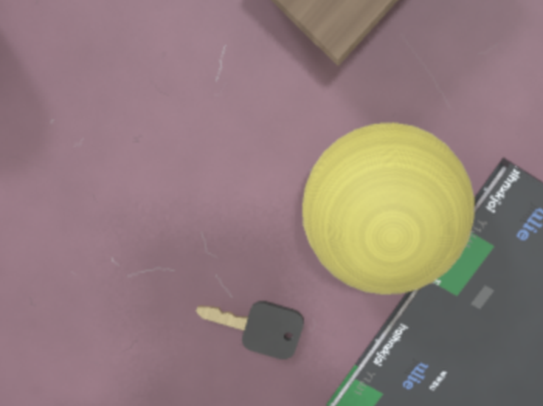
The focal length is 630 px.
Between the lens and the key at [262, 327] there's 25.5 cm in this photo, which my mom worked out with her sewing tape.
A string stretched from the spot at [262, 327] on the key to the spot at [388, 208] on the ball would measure 9.7 cm.
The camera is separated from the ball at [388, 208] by 18.1 cm.
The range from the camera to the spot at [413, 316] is 23.6 cm.
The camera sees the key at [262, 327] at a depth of 25.5 cm.
